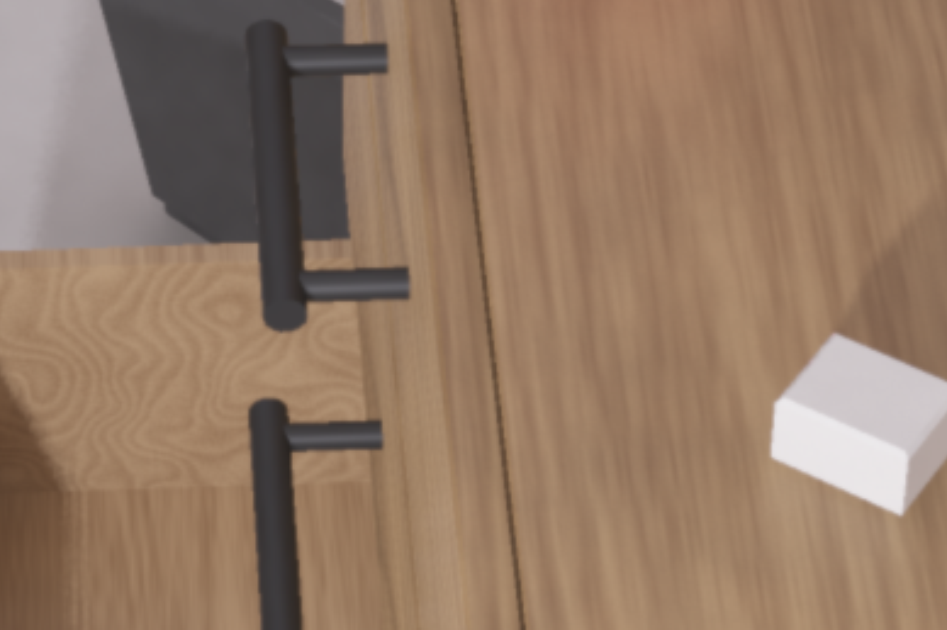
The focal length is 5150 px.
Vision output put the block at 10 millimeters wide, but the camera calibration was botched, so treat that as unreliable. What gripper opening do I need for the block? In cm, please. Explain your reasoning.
Depth ≈ 107.0 cm
Endpoints: (789, 388), (945, 457)
Size in the image = sqrt((945 - 789)^2 + (457 - 388)^2) = 171 px
Actual size = depth * size in the image / focal length = 107.0 * 171 / 5150 = 3.6 cm
